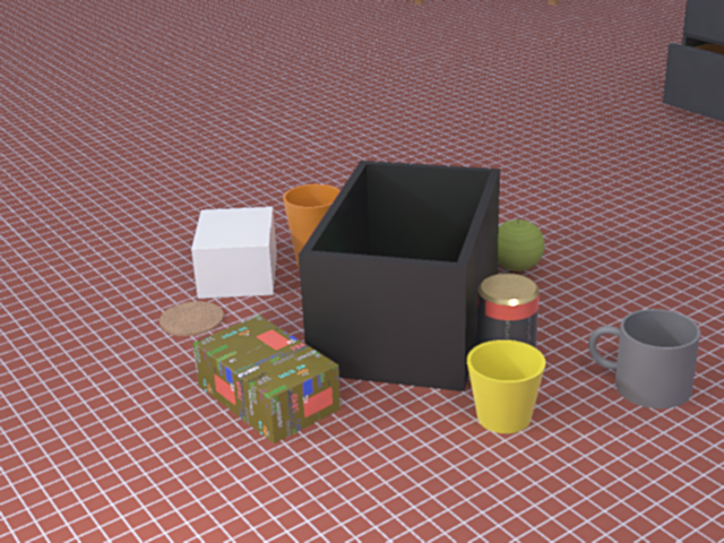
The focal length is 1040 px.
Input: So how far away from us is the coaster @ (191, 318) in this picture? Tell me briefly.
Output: The z-distance from the camera to the coaster @ (191, 318) is 1435 mm.
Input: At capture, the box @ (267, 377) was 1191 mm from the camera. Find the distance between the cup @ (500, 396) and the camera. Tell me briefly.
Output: The cup @ (500, 396) sits 1153 mm from the camera.
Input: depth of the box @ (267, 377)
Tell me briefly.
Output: The range from the camera to the box @ (267, 377) is 1191 mm.
